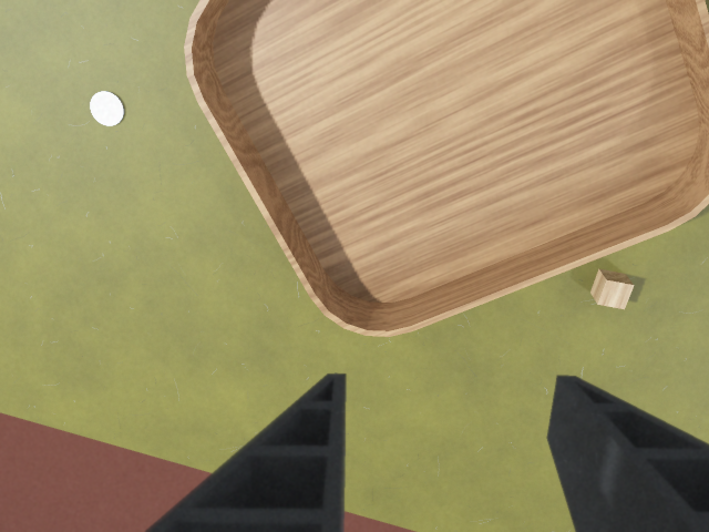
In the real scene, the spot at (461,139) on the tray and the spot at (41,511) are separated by 77 inches, point to point.
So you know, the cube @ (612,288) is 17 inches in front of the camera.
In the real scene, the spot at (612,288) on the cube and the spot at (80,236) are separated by 15 inches, point to point.
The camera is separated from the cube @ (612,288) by 17 inches.
